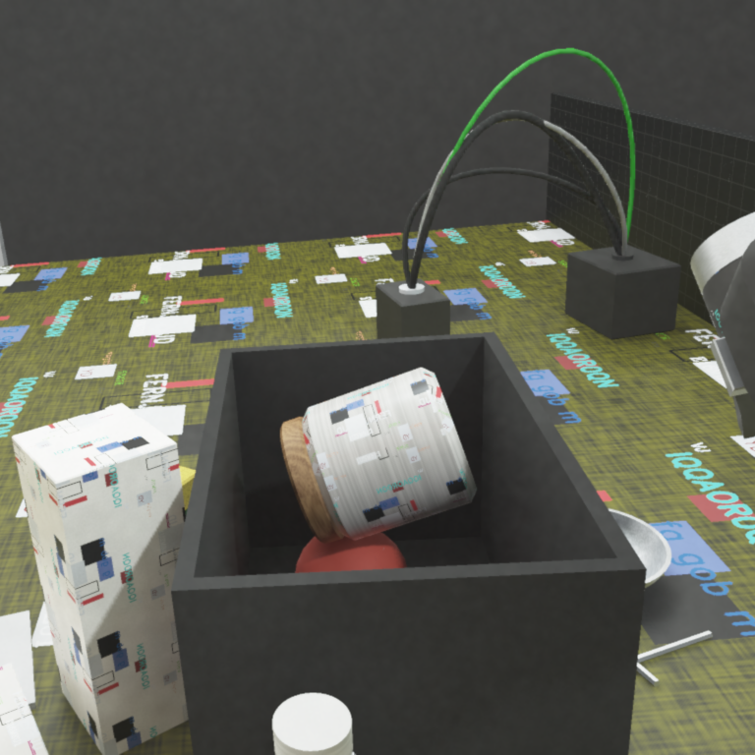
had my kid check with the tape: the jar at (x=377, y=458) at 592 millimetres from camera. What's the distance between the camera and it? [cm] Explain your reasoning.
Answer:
Depth = 59.2 cm (from the question)
There's nothing to calculate: the depth is 59.2 cm.
